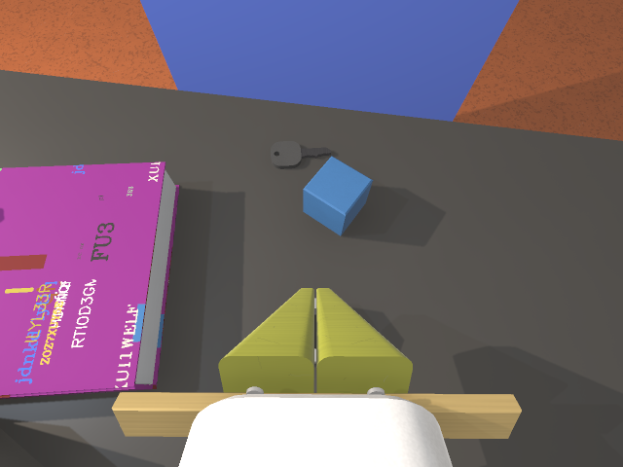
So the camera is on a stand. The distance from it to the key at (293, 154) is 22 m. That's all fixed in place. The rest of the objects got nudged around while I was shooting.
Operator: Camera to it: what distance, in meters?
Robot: About 0.241 m, going by the photo. Is 22 m a typo?
